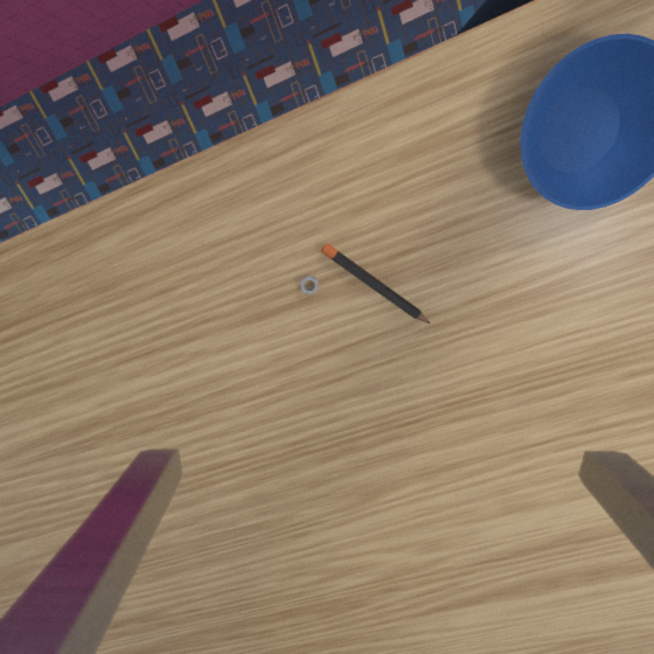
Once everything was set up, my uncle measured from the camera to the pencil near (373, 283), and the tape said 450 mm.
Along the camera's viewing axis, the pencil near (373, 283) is 450 mm out.
